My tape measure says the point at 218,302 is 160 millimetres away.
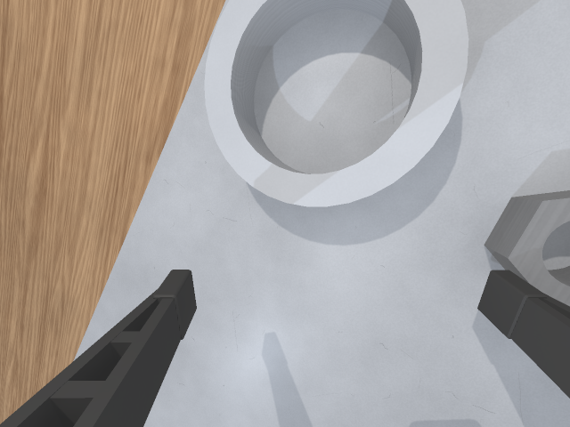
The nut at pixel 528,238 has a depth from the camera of 89 millimetres.
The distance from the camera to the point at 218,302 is 160 millimetres.
